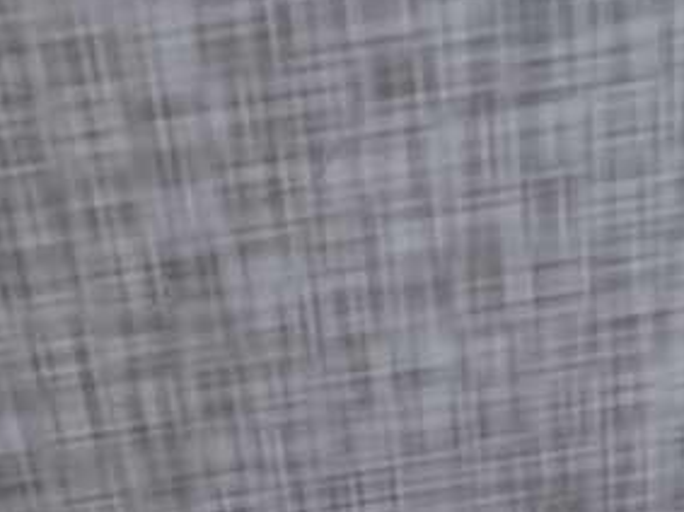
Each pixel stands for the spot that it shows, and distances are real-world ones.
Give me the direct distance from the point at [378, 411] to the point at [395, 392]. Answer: It's about 0.3 centimetres.
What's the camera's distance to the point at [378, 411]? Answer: Estimated at 11.2 centimetres.
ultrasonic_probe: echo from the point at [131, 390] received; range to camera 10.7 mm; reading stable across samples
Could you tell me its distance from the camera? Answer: 10.7 mm can't be right. It looks like about 10.7 centimetres.
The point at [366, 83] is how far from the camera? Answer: Approximately 10.1 centimetres.
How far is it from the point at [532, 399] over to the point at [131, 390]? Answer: ~4.1 centimetres
